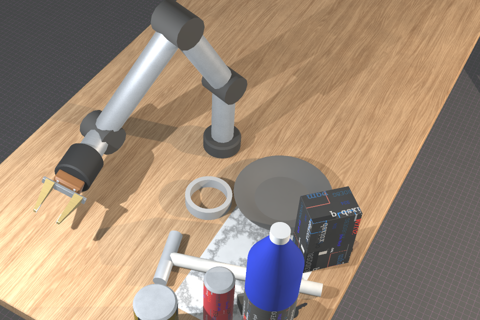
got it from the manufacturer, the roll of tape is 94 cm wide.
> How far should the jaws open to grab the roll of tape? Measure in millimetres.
About 94 millimeters, going by the photo. Is 94 cm a typo?
